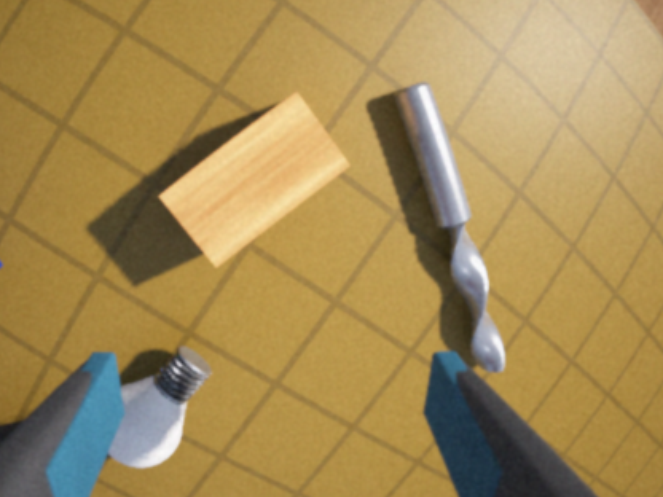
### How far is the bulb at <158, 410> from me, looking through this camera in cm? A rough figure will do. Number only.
15

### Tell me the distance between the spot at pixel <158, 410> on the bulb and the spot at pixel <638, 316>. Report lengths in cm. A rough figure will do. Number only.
21

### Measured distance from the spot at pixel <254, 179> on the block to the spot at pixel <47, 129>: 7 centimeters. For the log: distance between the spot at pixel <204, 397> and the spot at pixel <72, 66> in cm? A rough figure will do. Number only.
12

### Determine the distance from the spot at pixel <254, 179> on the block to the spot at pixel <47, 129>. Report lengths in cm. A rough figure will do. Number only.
7

